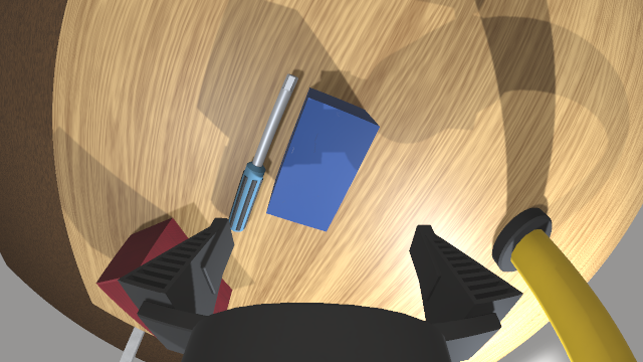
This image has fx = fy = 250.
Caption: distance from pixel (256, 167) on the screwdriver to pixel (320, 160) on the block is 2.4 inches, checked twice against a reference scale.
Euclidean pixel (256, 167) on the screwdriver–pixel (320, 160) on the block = 2.4 inches
